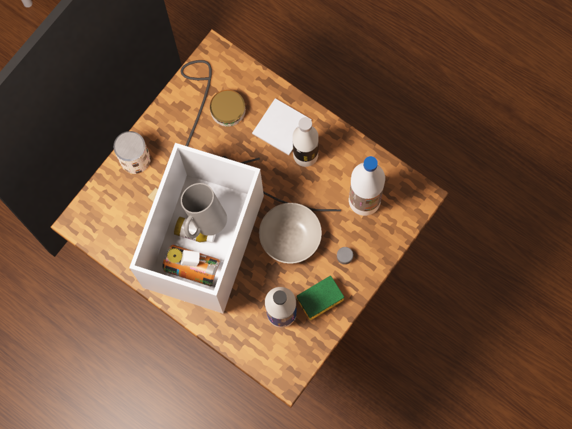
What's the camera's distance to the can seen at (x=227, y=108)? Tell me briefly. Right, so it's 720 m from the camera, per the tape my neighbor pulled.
It looks closer to 2.95 m, so I'd double-check that 720 m.
